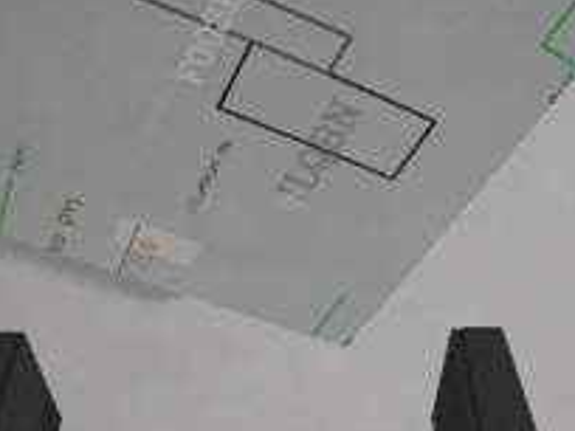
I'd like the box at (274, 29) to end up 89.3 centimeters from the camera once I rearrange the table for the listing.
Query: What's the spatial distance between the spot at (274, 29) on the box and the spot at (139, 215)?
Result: 6 centimeters
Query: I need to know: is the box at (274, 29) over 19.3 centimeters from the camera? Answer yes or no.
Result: no
